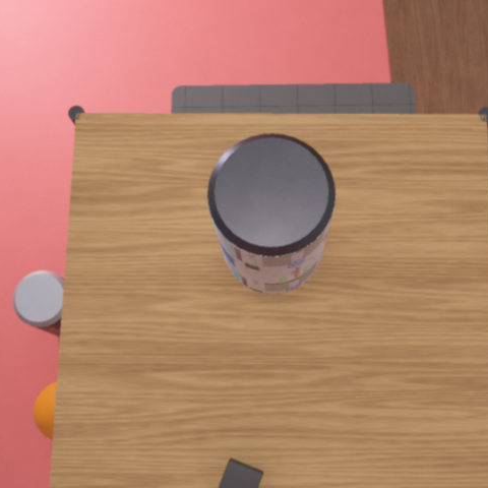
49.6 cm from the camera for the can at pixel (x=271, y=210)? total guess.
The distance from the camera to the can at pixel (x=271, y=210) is 38.1 cm.
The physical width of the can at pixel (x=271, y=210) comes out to 6.1 cm.
